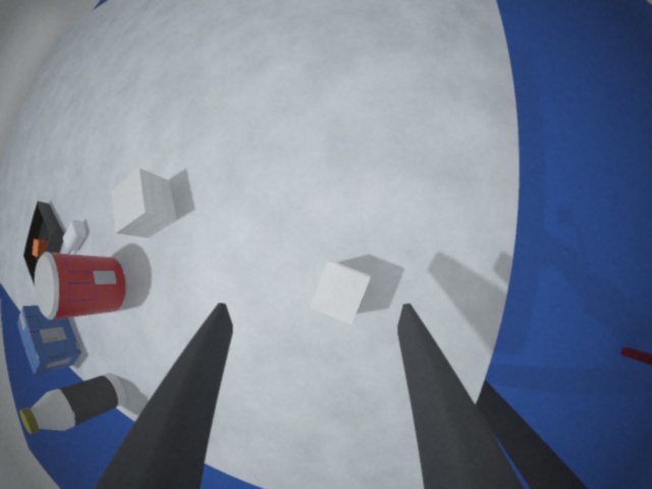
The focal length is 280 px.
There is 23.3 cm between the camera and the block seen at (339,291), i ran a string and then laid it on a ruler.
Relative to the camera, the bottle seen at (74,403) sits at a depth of 22.9 cm.
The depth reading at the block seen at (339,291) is 23.3 cm.
